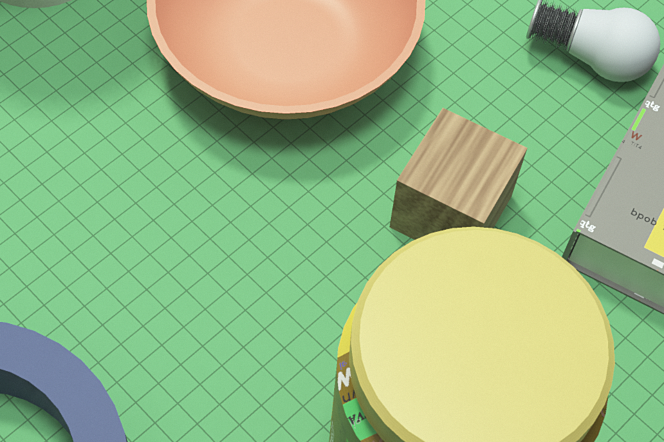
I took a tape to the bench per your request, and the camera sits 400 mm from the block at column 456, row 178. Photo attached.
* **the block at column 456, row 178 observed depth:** 400 mm
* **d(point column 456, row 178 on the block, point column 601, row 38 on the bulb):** 90 mm
